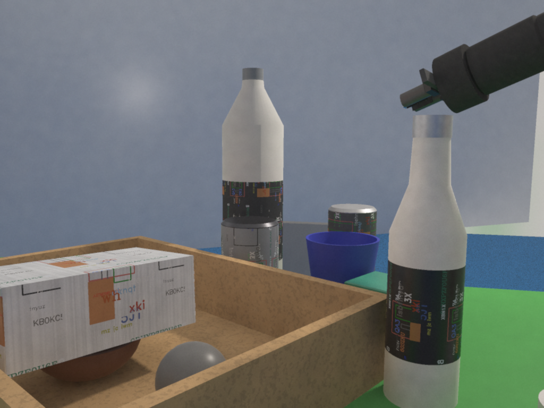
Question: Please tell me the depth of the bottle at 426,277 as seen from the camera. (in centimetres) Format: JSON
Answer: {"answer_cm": 37}

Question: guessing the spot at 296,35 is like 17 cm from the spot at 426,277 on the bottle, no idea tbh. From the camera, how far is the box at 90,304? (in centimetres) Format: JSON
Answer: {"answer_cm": 38.2}

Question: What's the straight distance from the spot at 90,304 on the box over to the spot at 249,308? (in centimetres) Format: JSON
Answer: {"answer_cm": 20.4}

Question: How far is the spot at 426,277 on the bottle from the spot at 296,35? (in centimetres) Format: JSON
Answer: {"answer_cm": 402.8}

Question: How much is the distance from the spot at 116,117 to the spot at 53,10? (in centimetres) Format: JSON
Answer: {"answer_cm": 82.2}

